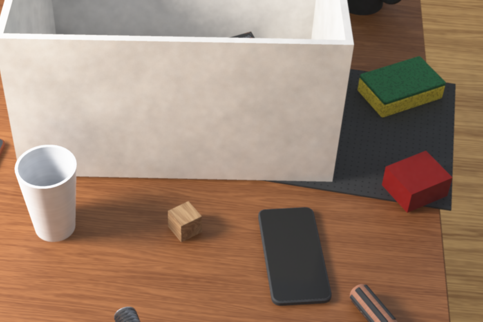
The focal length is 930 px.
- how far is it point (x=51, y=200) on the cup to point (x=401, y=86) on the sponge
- ~51.6 centimeters
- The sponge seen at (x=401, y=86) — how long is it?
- ~10.7 centimeters
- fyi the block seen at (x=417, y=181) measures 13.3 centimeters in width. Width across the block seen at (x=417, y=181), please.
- 13.3 centimeters
